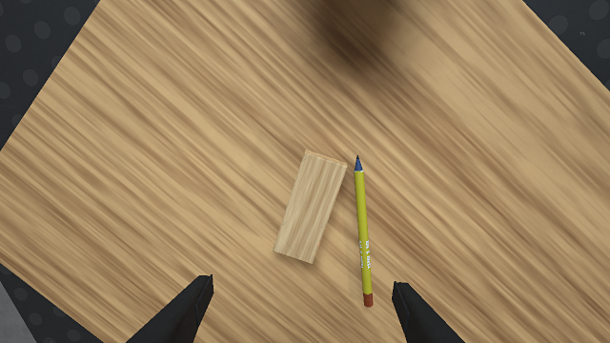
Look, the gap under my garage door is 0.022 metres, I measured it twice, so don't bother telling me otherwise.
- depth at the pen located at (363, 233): 0.239 metres
